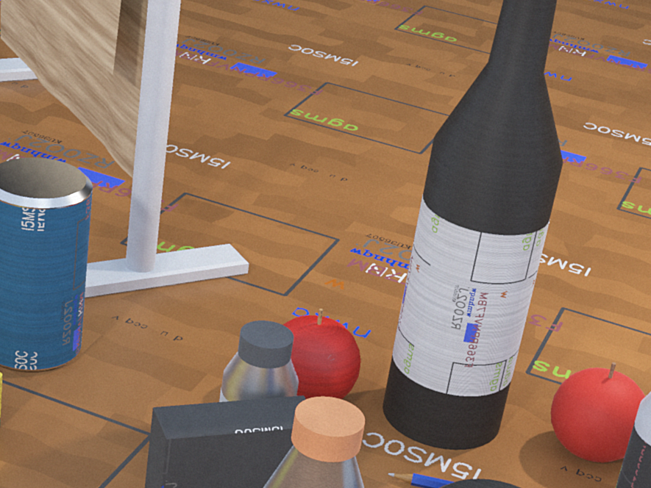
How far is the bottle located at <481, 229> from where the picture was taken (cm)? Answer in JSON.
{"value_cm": 83.6}
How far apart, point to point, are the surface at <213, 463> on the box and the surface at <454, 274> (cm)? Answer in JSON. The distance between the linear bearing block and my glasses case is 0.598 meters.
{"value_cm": 18.5}
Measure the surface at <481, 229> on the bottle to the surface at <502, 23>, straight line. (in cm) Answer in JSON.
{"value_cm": 11.6}
